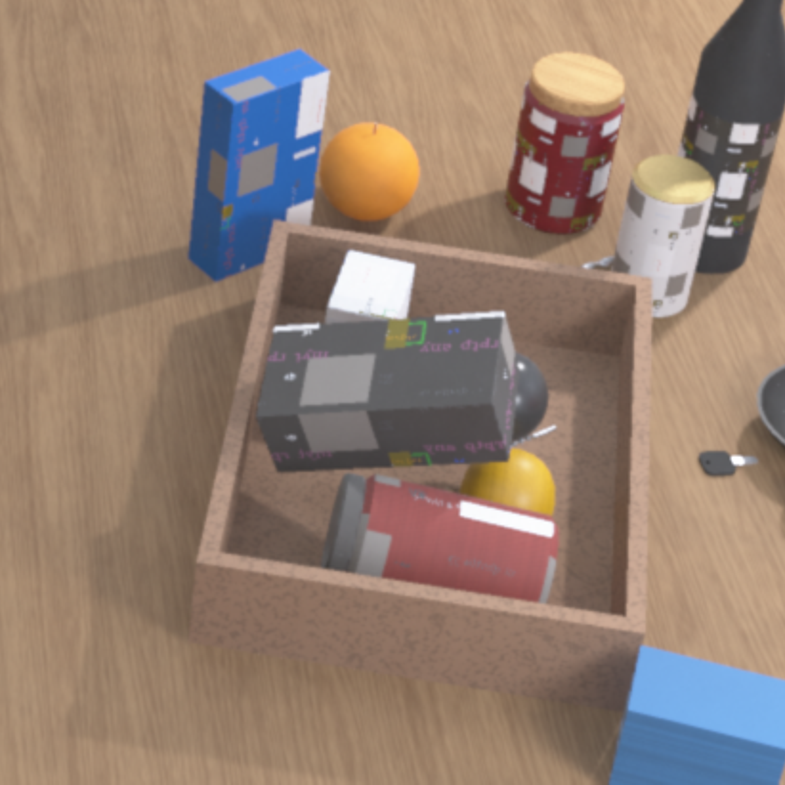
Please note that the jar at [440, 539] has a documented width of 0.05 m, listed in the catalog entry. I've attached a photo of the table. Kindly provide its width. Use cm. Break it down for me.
Real size = 5.0 cm (given)
No estimate is needed, so the answer is 5.0 cm.
